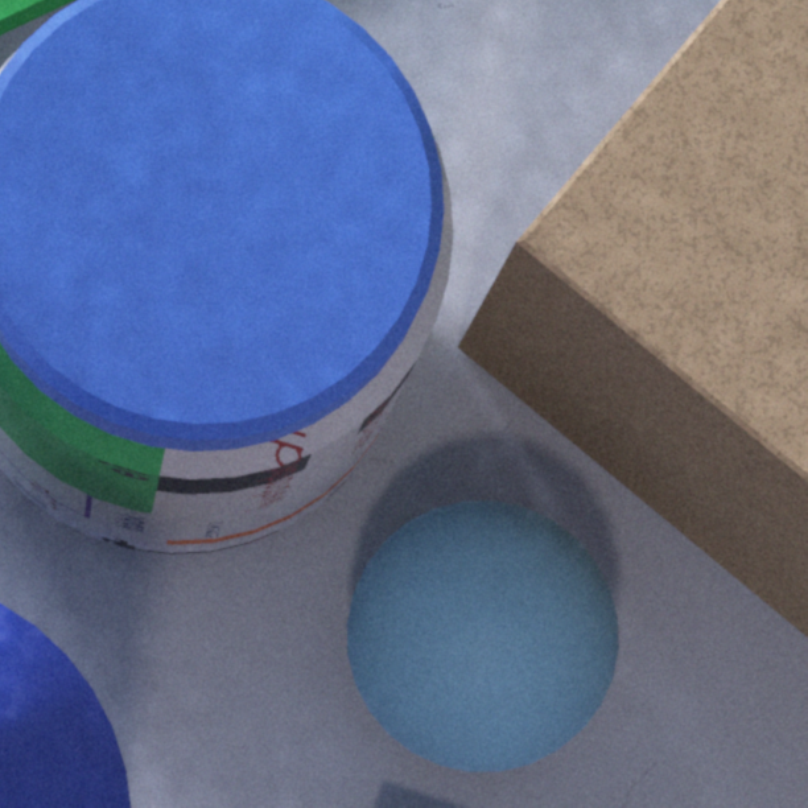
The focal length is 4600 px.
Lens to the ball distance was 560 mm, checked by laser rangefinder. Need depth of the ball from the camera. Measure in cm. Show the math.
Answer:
Distance from the camera = 56.0 cm, as given
So the depth is 56.0 cm.
